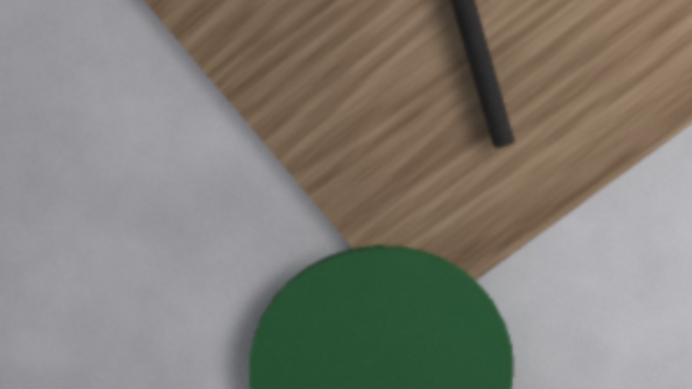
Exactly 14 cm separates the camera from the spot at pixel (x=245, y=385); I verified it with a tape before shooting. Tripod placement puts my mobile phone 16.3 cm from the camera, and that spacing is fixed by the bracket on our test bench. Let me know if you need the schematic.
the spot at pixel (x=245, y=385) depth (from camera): 14 cm
